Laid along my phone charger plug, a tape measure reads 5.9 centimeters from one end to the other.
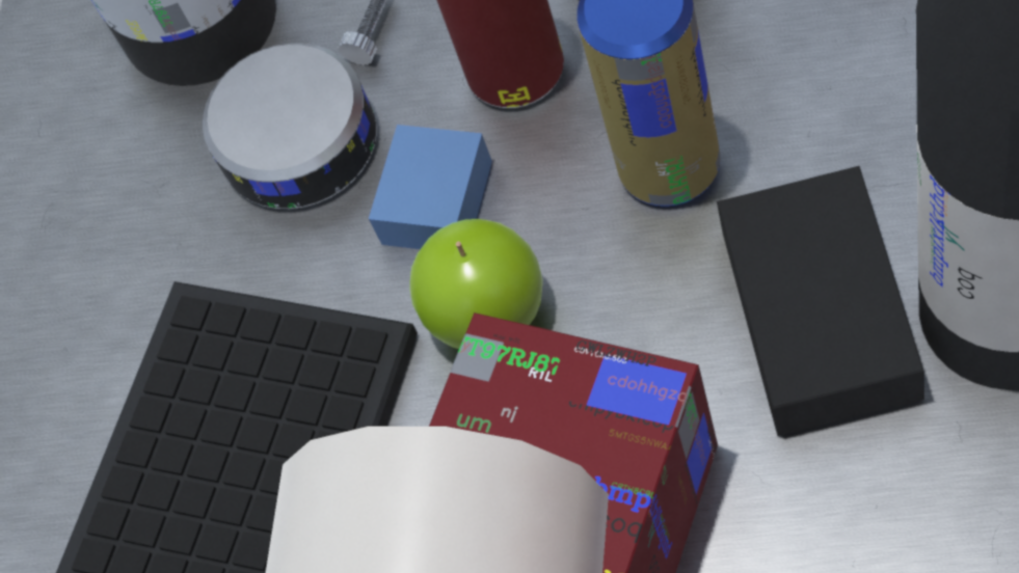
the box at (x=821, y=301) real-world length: 12 centimeters.
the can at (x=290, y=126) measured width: 8.2 centimeters.
